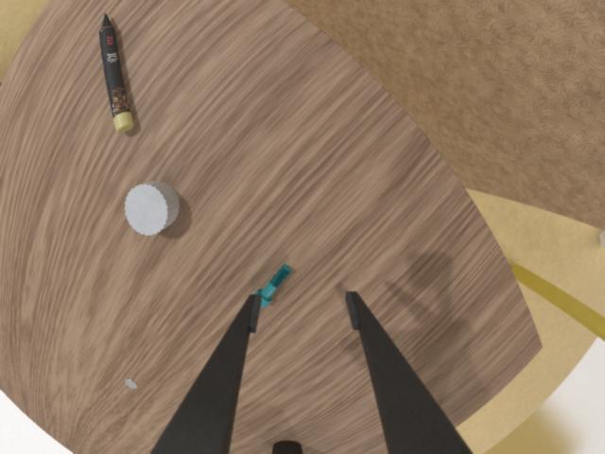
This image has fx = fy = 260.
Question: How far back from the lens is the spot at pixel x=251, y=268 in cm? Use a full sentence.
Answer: The distance between the lens and the spot at pixel x=251, y=268 is 23.5 cm.

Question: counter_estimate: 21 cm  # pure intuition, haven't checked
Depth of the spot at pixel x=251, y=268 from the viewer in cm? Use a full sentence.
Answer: The depth at the spot at pixel x=251, y=268 is 23.5 cm.

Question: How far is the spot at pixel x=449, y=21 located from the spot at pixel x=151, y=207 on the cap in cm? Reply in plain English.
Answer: Straight-line distance, the spot at pixel x=151, y=207 on the cap to the spot at pixel x=449, y=21: 56.9 cm.

